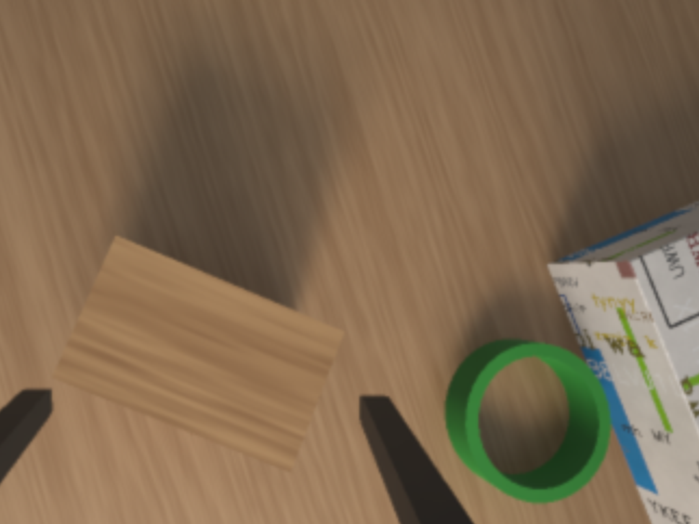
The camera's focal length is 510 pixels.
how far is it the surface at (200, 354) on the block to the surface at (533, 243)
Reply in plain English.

~245 millimeters

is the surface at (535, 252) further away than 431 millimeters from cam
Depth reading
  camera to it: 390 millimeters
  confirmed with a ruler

no

